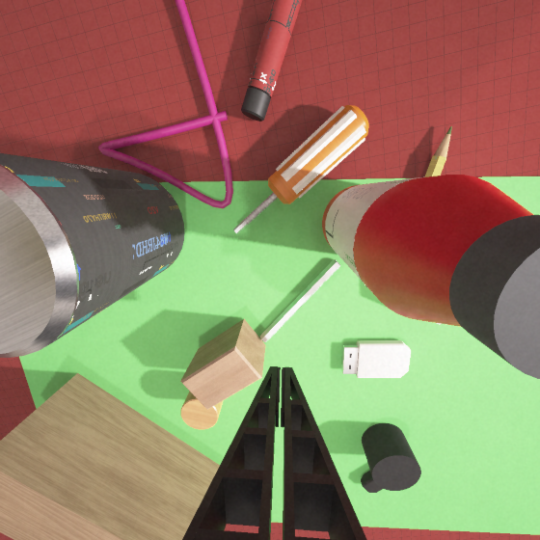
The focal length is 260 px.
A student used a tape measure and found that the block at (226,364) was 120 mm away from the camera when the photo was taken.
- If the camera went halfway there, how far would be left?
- 60 mm
